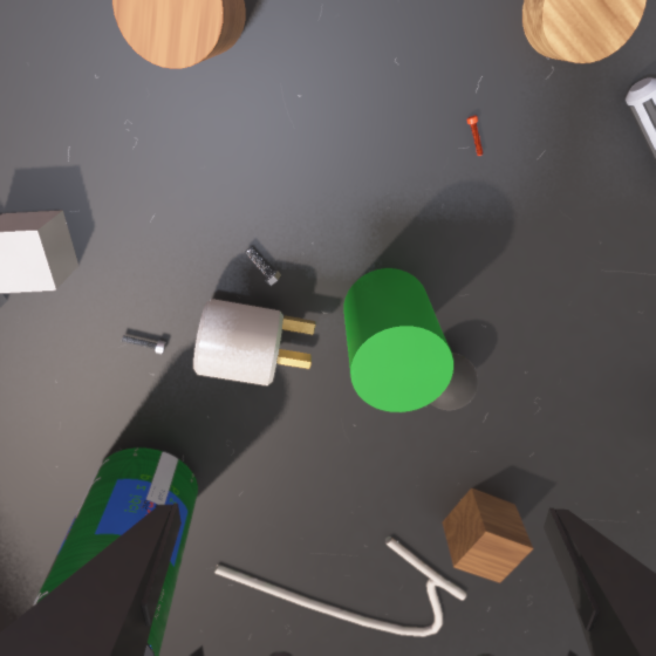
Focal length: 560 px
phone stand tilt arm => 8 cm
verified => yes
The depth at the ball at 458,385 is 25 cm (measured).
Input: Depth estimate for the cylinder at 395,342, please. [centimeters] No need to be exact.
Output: The camera is 21 cm from the cylinder at 395,342.
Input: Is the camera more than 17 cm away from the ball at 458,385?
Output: yes
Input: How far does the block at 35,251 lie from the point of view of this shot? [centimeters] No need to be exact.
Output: The camera is 22 cm from the block at 35,251.
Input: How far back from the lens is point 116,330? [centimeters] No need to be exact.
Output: It's 26 cm away.
